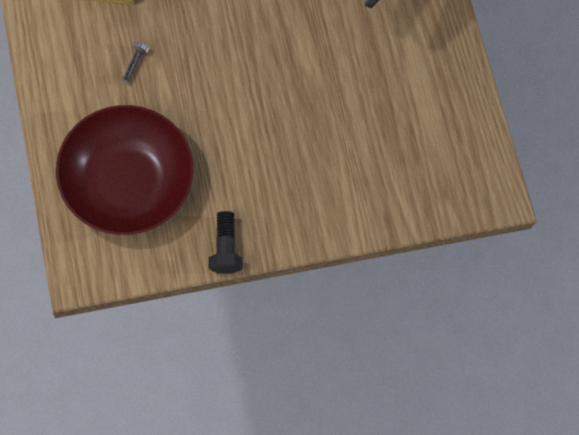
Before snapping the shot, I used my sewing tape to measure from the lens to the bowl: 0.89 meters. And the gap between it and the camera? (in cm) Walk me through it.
Depth = 89.0 cm (your figure)
No estimate is needed, so the answer is 89.0 cm.
